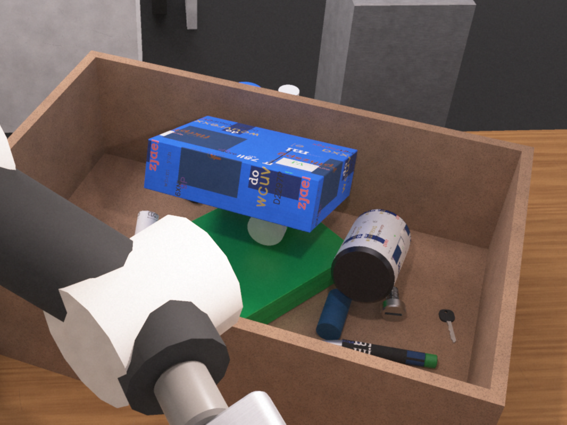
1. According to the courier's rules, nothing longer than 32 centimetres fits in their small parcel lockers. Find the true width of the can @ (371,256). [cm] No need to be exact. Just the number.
7
